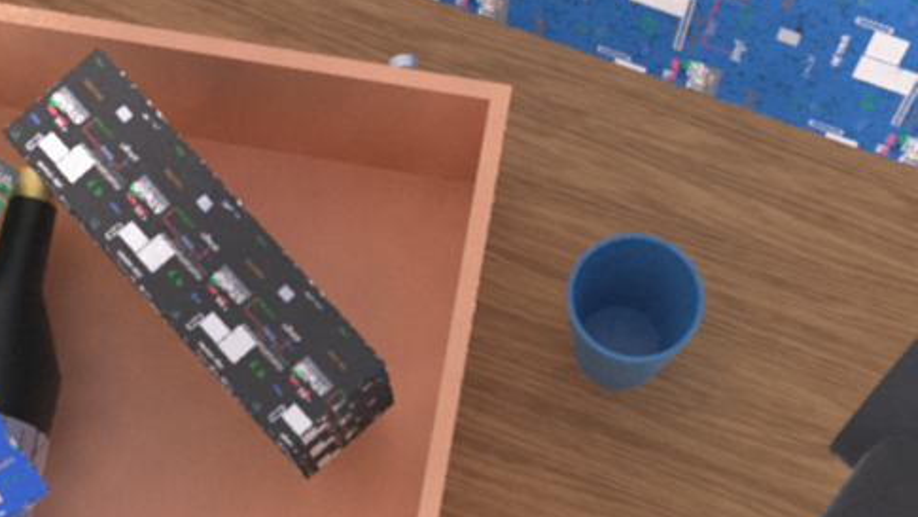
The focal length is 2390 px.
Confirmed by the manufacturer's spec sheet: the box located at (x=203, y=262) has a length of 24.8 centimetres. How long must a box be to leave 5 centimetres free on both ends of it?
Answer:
34.8 centimetres.
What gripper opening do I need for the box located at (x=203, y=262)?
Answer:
6.6 centimetres.
